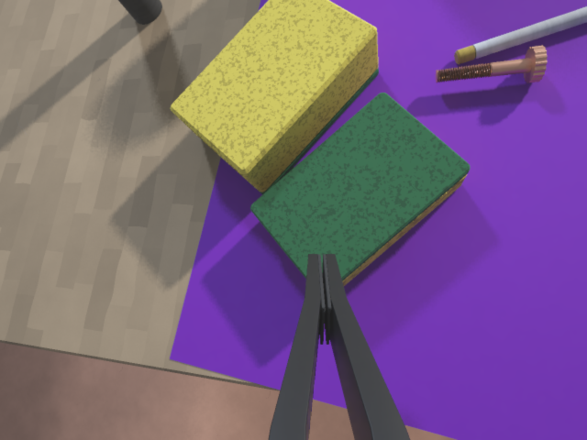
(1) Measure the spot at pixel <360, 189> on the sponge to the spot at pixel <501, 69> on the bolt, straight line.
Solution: Approx. 0.108 m.
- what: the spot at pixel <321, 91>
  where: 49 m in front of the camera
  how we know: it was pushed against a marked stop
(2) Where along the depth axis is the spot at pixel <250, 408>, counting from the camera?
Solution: Approx. 0.84 m.
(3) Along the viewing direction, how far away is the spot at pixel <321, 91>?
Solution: About 0.204 m, going by the photo. Is 49 m a typo?
